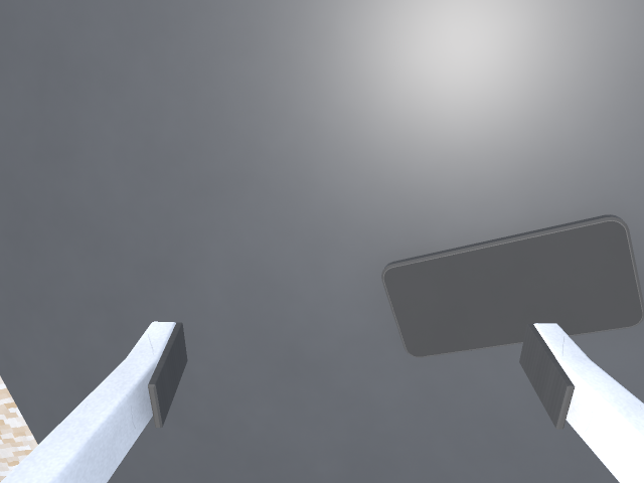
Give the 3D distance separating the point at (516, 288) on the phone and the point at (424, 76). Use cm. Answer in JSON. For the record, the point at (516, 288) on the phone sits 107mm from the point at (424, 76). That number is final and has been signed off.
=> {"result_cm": 10.7}
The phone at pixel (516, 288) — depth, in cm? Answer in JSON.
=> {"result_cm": 23.9}
